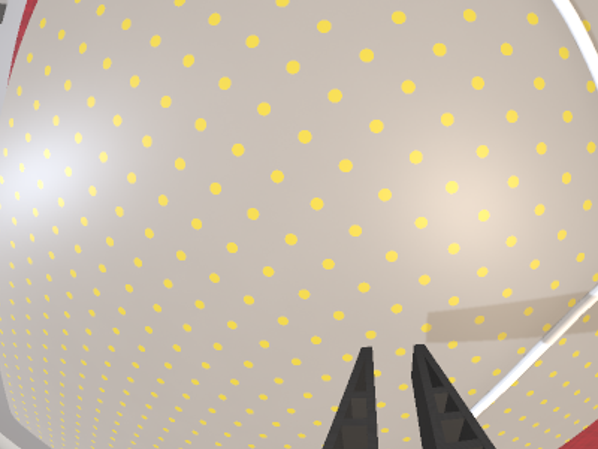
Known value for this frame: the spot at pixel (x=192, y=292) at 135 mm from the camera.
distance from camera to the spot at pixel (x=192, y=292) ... 135 mm.
